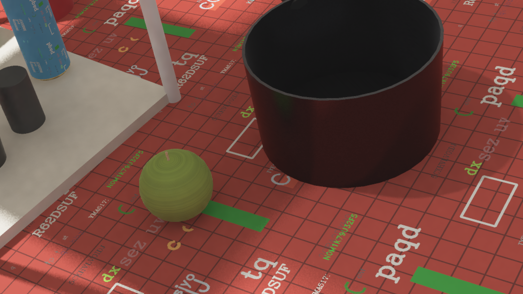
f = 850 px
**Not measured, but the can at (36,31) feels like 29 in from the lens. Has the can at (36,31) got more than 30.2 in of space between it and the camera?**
Yes.

